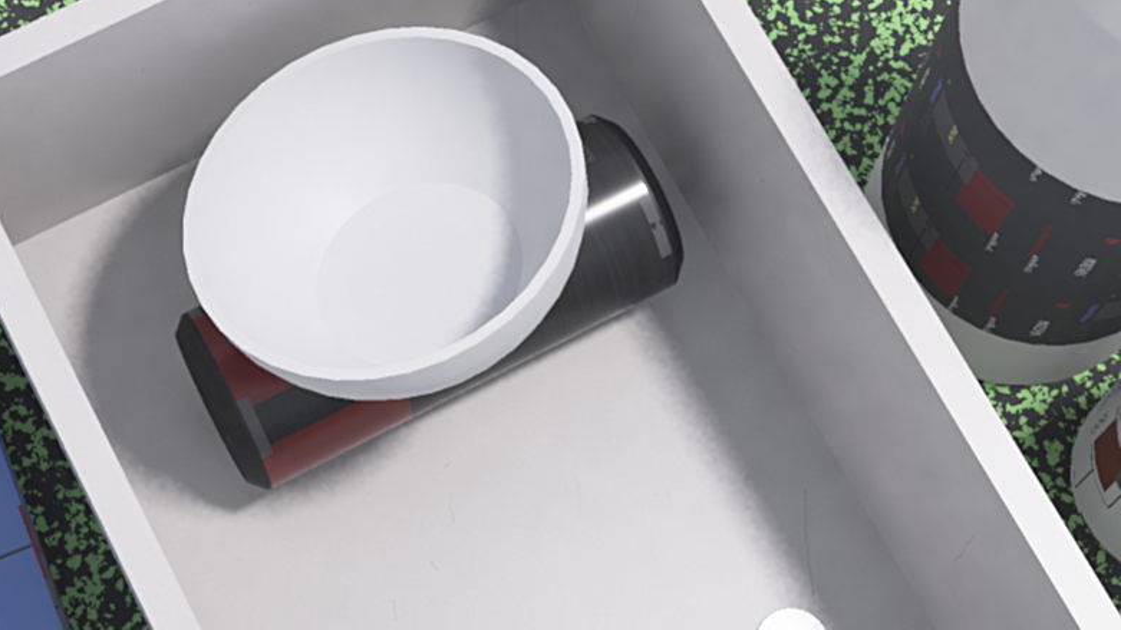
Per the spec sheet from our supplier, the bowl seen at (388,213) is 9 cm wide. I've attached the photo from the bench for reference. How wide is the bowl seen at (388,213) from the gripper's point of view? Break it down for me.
Physical size ≈ 9.0 cm (your figure)
So the width is 9.0 cm.
